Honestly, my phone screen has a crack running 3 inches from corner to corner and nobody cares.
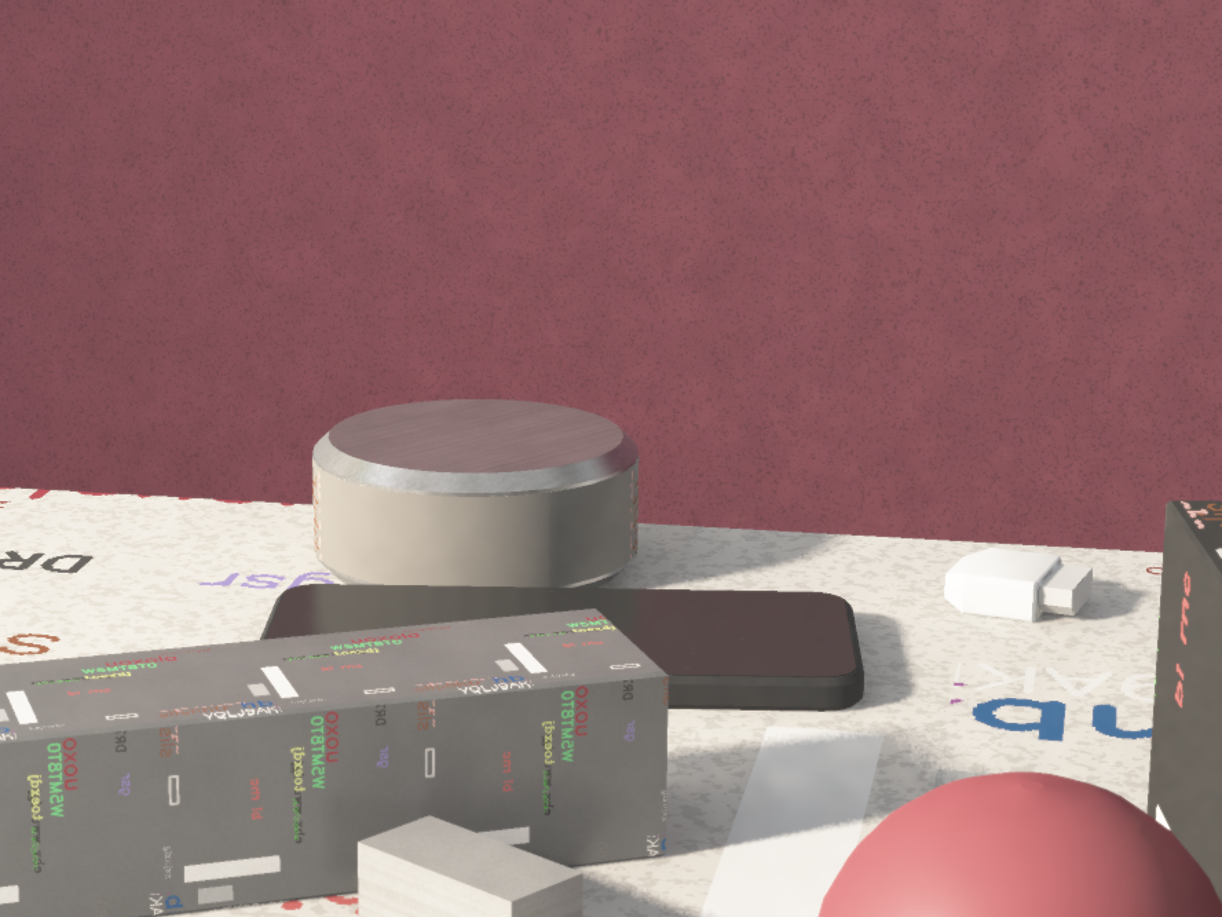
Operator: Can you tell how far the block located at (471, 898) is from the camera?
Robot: 22.1 inches.
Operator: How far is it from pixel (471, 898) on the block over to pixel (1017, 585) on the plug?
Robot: 9.6 inches.
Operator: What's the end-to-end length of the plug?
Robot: 1.4 inches.
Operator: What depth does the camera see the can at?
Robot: 29.9 inches.
